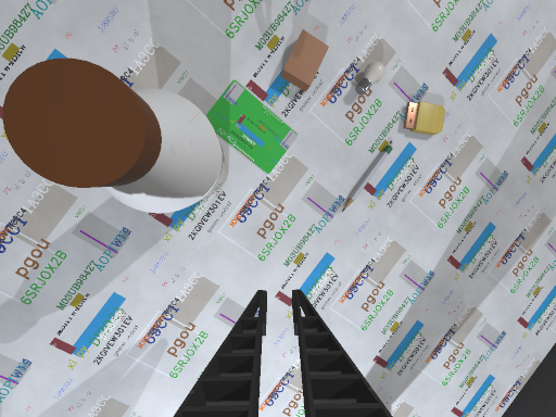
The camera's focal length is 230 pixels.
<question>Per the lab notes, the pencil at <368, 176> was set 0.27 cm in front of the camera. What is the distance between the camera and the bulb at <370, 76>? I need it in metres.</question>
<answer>approximately 0.241 meters</answer>
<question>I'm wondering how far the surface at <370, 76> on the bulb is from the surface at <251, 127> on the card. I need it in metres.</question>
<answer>approximately 0.135 meters</answer>
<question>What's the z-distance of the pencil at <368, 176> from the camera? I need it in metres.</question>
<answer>About 0.265 meters, going by the photo. Is 0.27 cm a typo?</answer>
